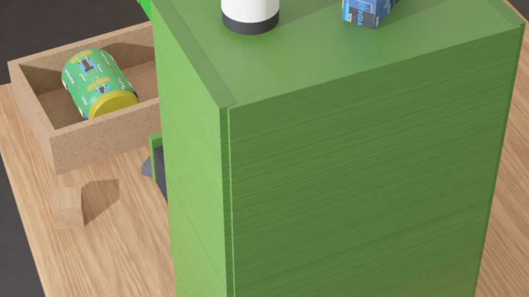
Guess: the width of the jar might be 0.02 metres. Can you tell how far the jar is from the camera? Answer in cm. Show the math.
Actual span ≈ 8.4 cm
Opposite edges: (72, 99), (120, 70)
Apparent span = sqrt((120 - 72)^2 + (99 - 70)^2) = 56 px
Focal length ≈ 1060 px
Distance = focal length * actual span / apparent span = 1060 * 8.4 / 56 = 159.0 cm
